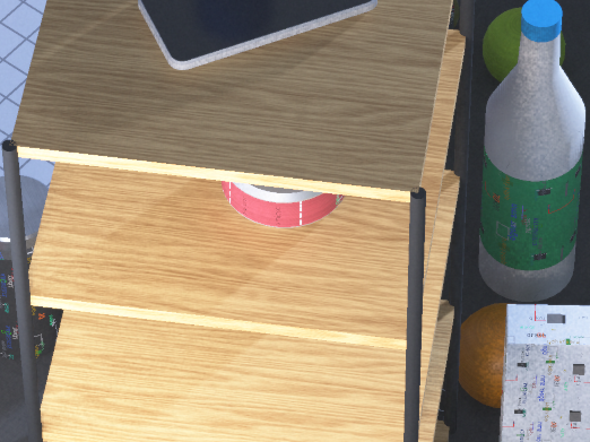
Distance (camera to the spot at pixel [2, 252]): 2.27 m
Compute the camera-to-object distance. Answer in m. 2.27 m
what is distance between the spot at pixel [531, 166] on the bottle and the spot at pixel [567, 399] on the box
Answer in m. 0.14 m
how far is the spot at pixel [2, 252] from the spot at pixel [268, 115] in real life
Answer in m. 0.42 m
